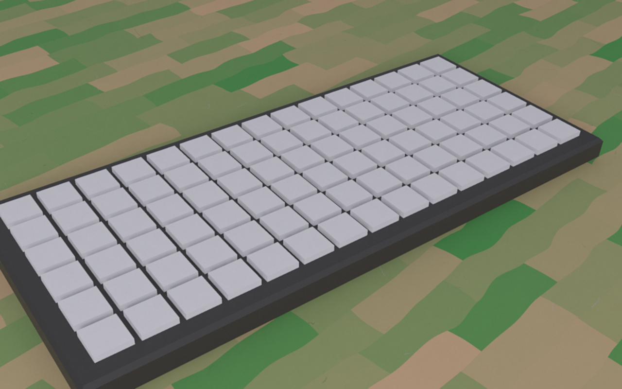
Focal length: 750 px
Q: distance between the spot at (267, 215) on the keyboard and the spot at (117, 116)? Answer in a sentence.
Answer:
I'd say 14.9 centimetres.
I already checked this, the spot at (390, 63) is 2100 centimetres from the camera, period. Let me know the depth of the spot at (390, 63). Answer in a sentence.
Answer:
That 2100 centimetres doesn't fit this picture. I'd estimate 51.1 centimetres.
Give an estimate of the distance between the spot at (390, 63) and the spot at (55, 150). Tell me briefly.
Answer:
Close to 22.7 centimetres.
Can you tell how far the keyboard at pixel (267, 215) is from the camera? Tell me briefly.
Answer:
Close to 34.4 centimetres.
